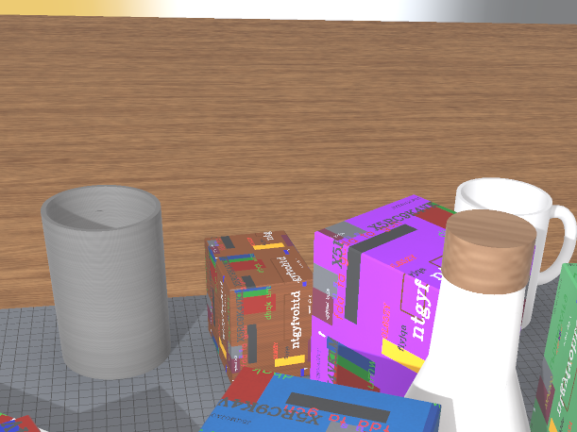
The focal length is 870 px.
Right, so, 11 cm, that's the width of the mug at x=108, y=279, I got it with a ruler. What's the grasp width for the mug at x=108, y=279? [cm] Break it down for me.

True span: about 11.0 cm (given)
There's nothing to calculate: the width is 11.0 cm.
